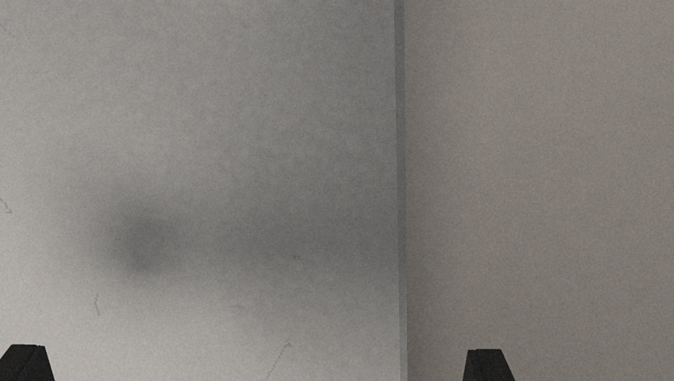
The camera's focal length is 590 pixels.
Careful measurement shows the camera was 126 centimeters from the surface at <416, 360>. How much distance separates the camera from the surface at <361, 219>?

Roughly 13.3 centimeters.

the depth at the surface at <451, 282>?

Roughly 116 centimeters.

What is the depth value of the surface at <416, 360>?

126 centimeters.

